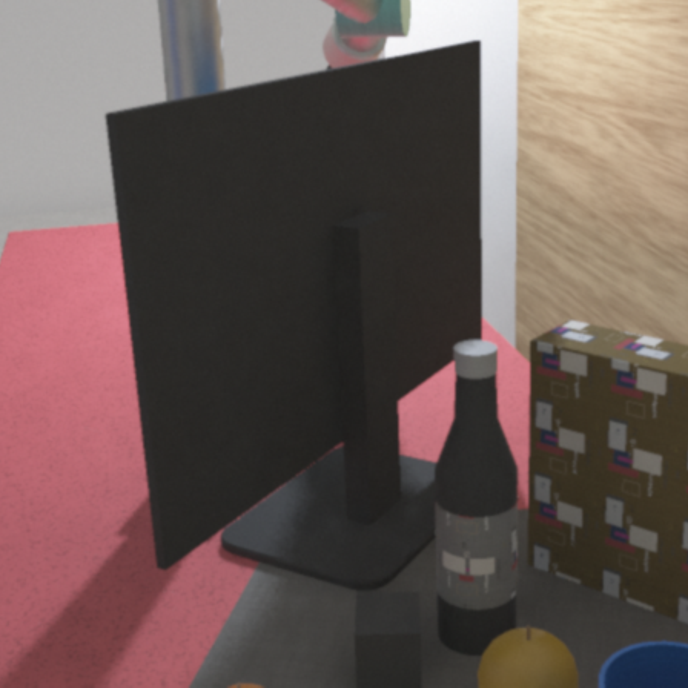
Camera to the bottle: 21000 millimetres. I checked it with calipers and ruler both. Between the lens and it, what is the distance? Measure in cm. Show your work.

21000 millimetres can't be right, so I'll go by the picture.
Physical size ≈ 23.6 cm
Opposite edges: (476, 340), (476, 654)
Apparent size = 654 - 340 = 314 px
Focal length ≈ 1100 px
Distance = focal length × physical size / apparent size = 1100 × 23.6 / 314 = 82.7 cm
